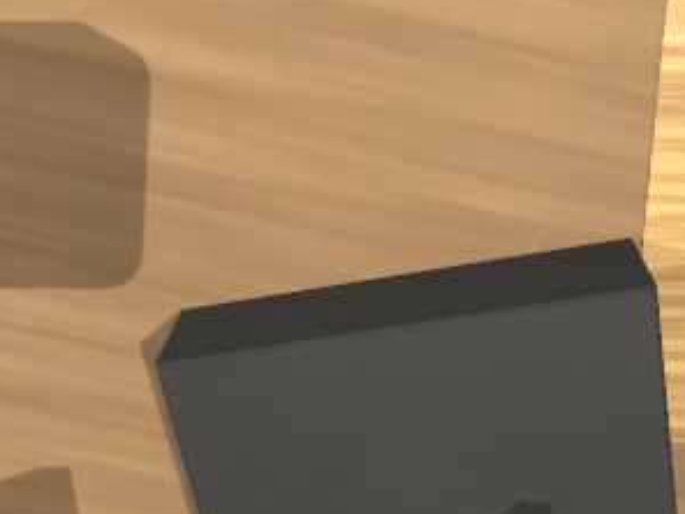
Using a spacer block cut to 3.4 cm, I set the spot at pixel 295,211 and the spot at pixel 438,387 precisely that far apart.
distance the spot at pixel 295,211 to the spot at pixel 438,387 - 3.4 cm
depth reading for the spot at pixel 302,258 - 16.6 cm
